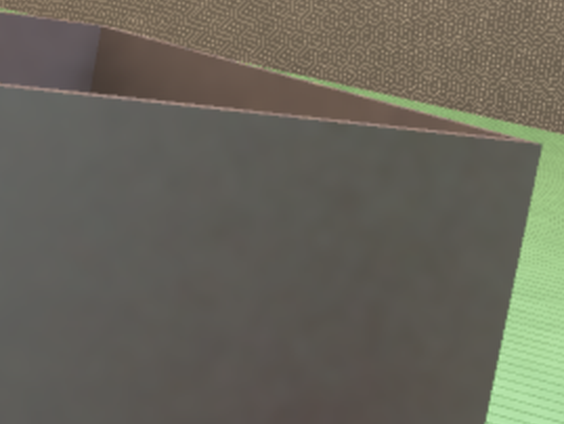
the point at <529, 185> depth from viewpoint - 93.3 centimeters
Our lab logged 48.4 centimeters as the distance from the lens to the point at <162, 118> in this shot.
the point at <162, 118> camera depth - 48.4 centimeters
